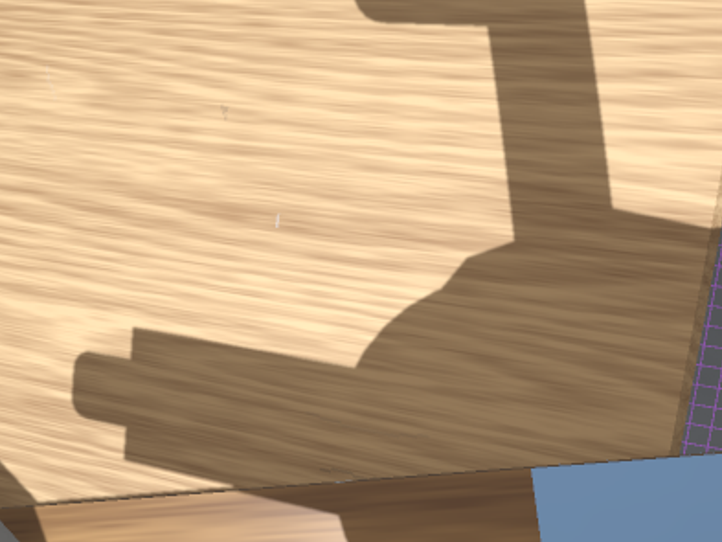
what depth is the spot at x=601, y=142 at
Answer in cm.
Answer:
Looks like 13.3 centimetres.
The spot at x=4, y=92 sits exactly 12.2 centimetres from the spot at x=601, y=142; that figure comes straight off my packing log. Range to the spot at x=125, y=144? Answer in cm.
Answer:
That's 15.2 centimetres.
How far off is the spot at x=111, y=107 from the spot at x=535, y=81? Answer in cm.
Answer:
8.4 centimetres
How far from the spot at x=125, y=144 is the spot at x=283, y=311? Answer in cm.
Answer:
4.8 centimetres
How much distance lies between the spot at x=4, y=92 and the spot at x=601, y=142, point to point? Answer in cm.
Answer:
I get 12.2 centimetres.
